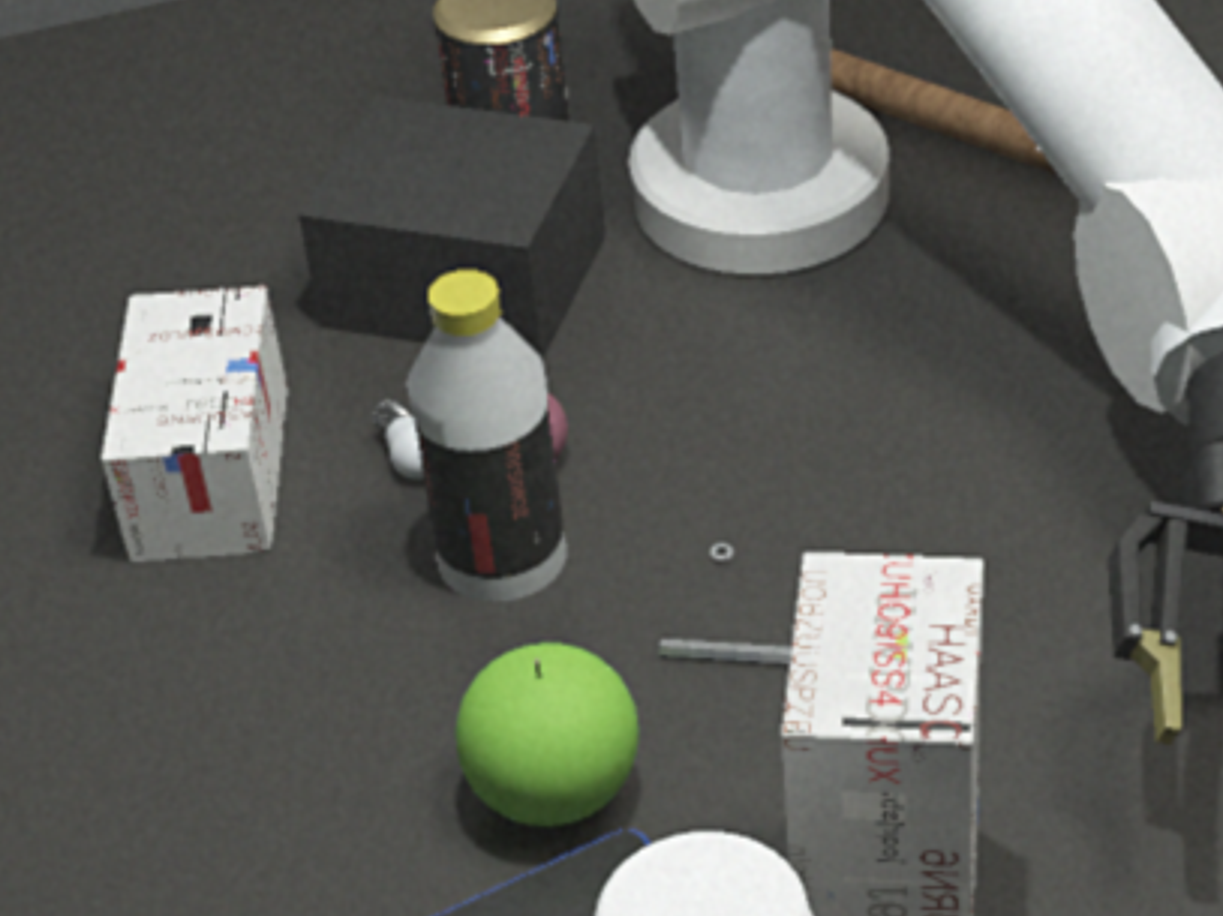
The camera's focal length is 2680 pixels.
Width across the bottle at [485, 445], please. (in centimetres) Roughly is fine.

6 cm.

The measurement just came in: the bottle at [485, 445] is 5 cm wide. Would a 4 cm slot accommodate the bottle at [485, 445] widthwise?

No.

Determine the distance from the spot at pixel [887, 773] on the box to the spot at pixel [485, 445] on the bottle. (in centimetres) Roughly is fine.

26 cm.

